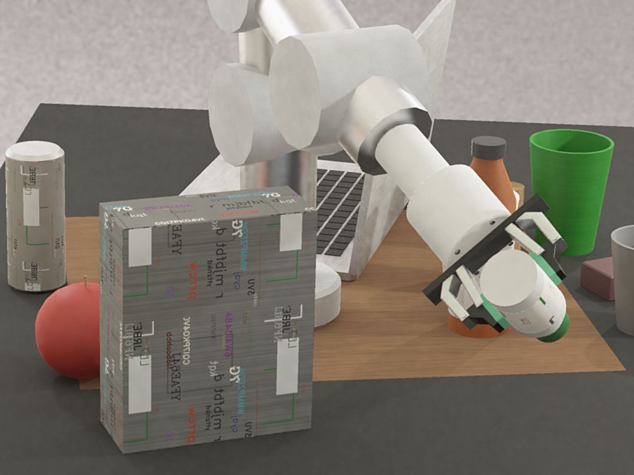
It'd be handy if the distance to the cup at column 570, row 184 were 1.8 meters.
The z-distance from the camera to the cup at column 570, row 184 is 2.06 meters.
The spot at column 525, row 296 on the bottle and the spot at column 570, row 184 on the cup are 0.58 meters apart.
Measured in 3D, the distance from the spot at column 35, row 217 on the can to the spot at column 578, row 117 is 3.15 meters.
